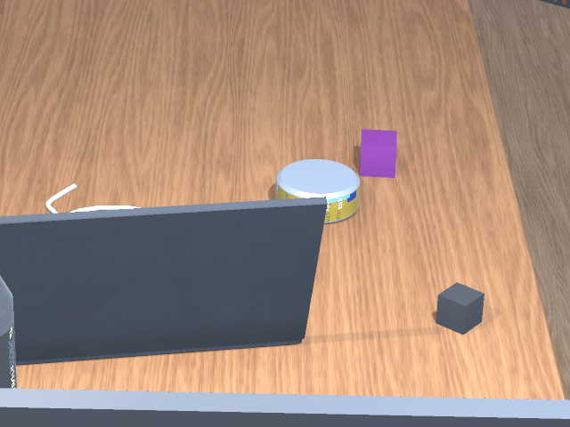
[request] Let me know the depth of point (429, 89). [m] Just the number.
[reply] 2.24
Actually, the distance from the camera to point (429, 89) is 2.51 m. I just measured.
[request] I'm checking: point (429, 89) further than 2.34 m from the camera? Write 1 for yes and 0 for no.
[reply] 1
